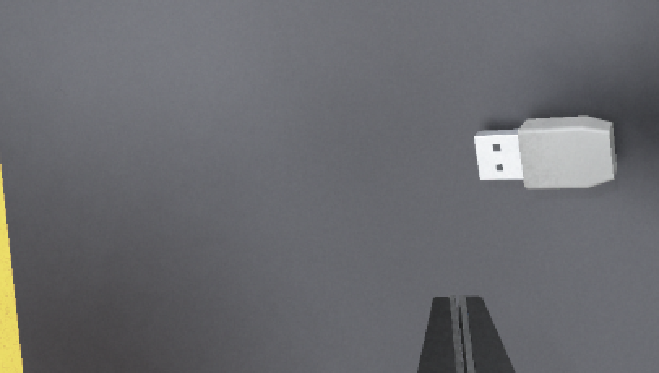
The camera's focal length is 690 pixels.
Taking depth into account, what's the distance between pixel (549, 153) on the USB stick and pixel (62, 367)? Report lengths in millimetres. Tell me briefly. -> Close to 232mm.
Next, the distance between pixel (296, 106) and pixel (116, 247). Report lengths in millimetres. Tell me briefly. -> About 100mm, straight-line.
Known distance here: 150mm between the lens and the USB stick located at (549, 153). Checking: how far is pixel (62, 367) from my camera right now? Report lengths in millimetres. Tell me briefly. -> 286mm from the camera.
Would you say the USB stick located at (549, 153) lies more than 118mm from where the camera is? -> yep
